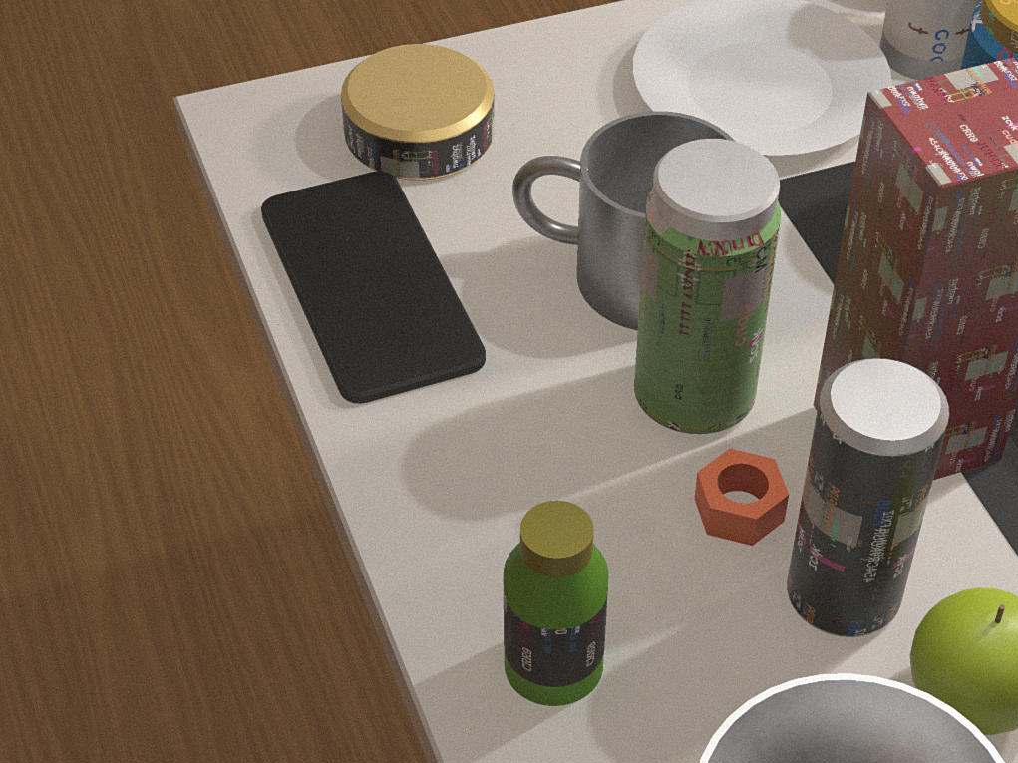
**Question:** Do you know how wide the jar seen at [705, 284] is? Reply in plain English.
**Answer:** That'd be about 5.9 cm.

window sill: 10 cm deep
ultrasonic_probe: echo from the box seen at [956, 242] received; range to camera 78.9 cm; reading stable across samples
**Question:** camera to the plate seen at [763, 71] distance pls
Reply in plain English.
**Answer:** The camera is 111.7 cm from the plate seen at [763, 71].

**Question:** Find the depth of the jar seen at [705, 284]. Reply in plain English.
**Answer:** 84.9 cm.

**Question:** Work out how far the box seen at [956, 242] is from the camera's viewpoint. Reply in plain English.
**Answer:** I'll go with the given 78.9 cm.

